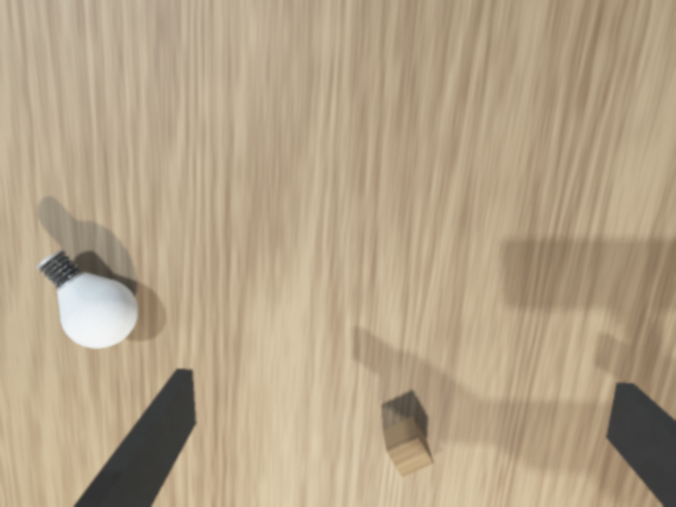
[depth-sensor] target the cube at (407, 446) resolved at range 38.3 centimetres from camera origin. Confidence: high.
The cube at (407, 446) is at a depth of 38.3 centimetres.
